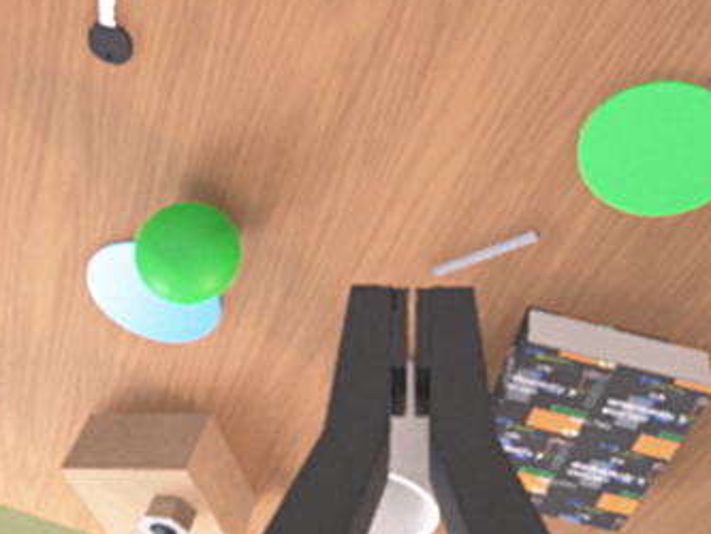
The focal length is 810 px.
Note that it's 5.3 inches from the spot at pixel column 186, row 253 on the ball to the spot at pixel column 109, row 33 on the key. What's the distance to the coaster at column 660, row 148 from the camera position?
Seen from the camera, the coaster at column 660, row 148 lies at a depth of 17.2 inches.
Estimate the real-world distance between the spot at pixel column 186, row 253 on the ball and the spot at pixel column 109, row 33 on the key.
The direct distance between the spot at pixel column 186, row 253 on the ball and the spot at pixel column 109, row 33 on the key works out to 5.3 inches.
